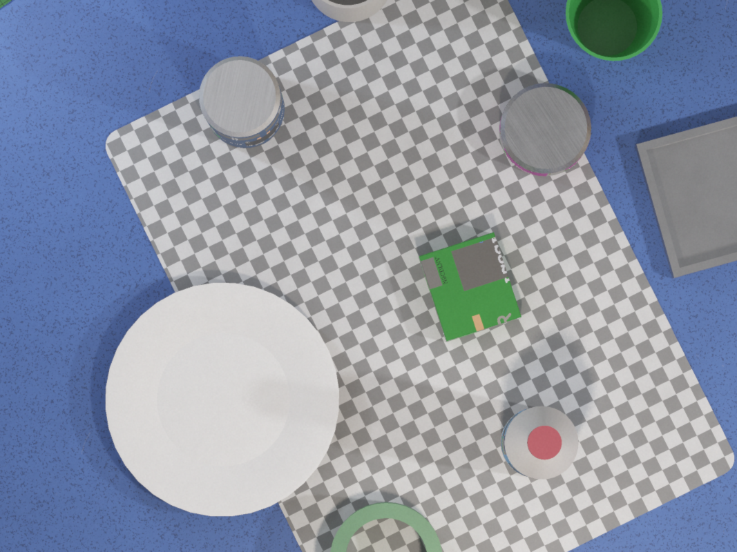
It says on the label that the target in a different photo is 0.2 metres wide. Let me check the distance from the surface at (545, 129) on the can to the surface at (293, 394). approx 0.34 metres
